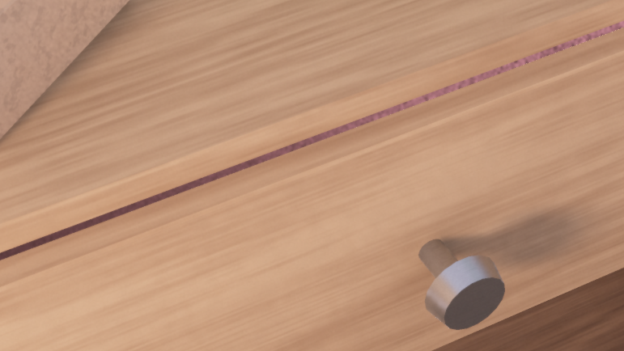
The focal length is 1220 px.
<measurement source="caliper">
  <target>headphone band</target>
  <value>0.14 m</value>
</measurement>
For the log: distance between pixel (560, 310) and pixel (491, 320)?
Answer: 0.172 m
